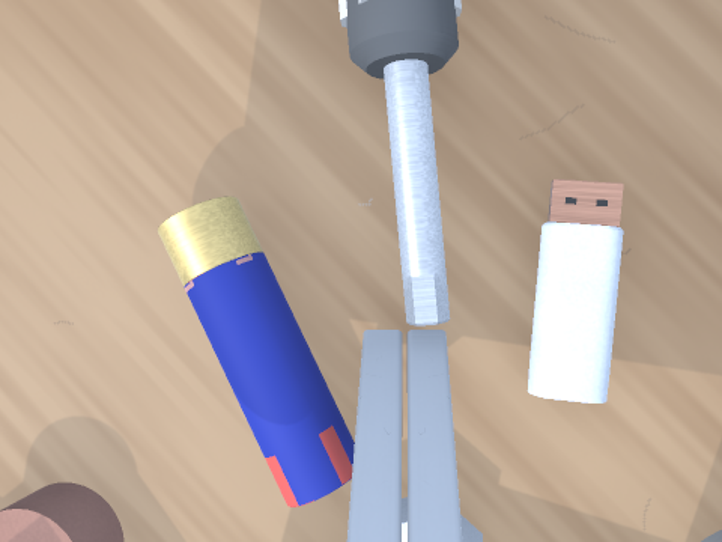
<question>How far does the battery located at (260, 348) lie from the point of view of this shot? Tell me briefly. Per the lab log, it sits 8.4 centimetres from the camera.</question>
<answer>That's 8.4 centimetres.</answer>
